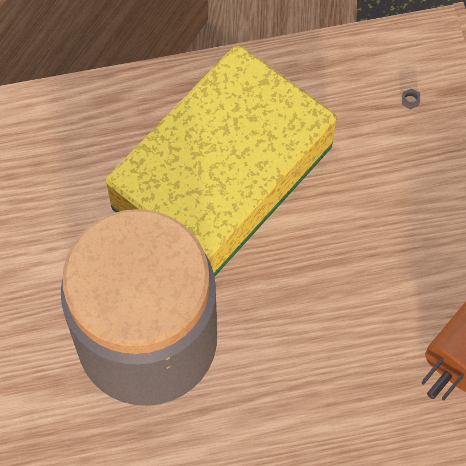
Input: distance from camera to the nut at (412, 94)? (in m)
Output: 0.753 m
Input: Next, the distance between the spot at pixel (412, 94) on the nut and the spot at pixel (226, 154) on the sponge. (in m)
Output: 0.123 m
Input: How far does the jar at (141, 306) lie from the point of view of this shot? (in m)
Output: 0.607 m
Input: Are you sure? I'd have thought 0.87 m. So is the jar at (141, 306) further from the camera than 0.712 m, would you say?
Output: no
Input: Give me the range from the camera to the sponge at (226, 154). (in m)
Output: 0.704 m
